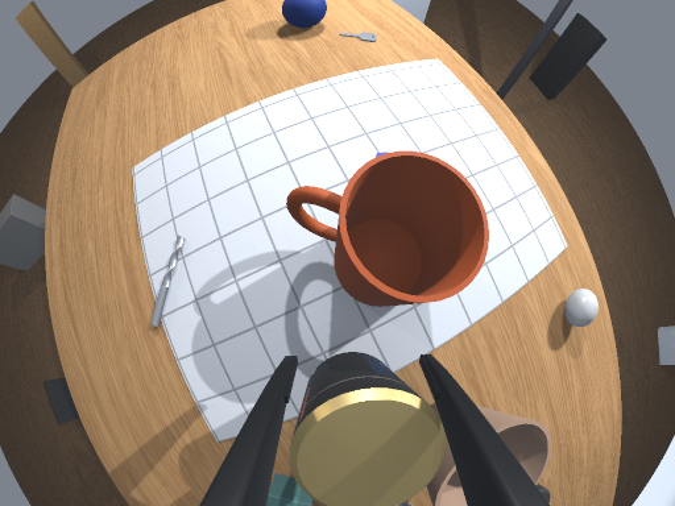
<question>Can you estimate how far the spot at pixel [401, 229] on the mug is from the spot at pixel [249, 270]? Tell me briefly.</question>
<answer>About 13.5 centimeters.</answer>
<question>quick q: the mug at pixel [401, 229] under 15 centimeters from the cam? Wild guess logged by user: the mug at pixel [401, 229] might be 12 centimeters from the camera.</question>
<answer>no</answer>
